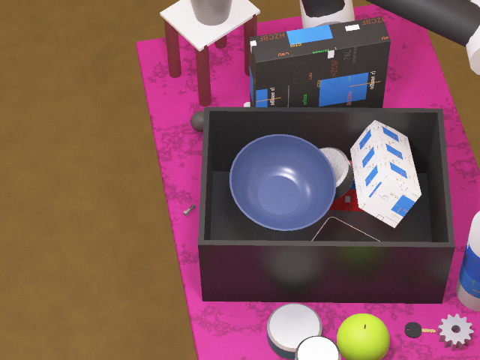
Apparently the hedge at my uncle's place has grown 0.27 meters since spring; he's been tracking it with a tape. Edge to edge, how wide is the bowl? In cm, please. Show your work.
Depth ≈ 195.4 cm
Edge pixels: (229, 183), (335, 183)
Size in pixels = 335 - 229 = 106 px
Focal length ≈ 1270 px
True size = depth · size in pixels / focal length = 195.4 · 106 / 1270 = 16.3 cm
